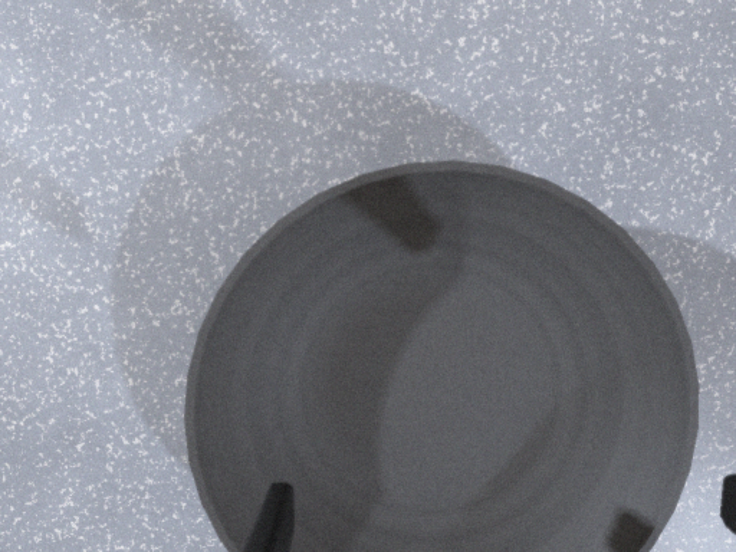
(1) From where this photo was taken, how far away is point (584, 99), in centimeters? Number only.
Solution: 17
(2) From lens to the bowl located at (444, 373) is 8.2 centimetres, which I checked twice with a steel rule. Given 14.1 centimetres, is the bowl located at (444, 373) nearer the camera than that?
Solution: Yep
